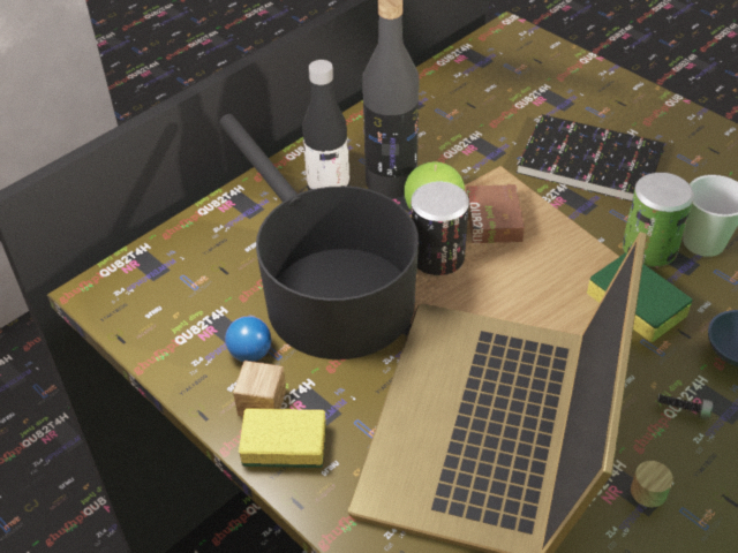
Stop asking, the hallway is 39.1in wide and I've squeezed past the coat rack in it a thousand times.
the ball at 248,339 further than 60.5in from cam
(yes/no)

no

